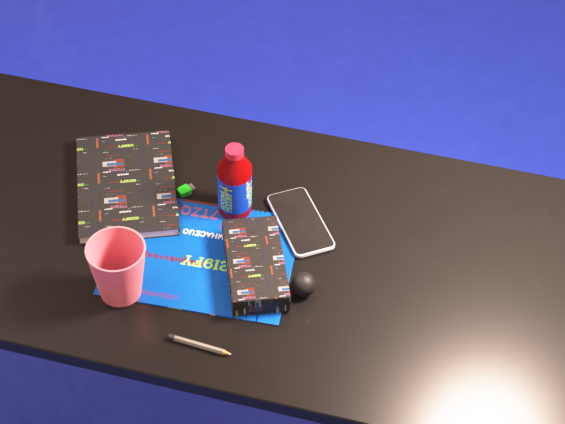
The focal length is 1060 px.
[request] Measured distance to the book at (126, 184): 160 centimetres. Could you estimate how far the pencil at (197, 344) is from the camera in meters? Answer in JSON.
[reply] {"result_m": 1.41}
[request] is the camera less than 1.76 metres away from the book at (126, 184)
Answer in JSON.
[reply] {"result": true}
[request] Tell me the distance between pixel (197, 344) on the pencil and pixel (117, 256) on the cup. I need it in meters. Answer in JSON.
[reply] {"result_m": 0.17}
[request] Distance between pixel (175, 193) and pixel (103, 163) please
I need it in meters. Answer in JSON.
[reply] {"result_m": 0.13}
